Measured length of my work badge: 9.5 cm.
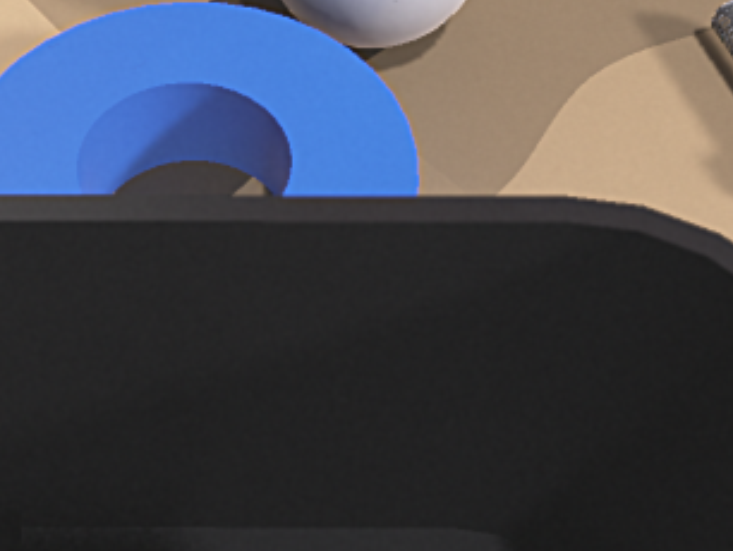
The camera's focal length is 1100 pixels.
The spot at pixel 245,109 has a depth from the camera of 17.1 cm.
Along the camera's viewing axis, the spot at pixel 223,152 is 18.2 cm out.
